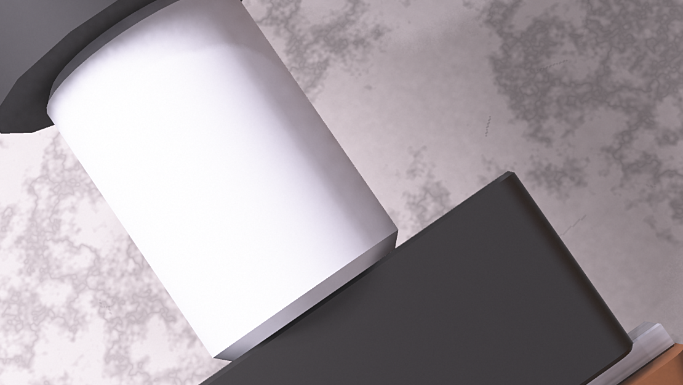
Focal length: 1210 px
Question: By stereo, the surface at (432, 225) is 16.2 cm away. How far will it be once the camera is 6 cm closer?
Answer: 10.2 cm.

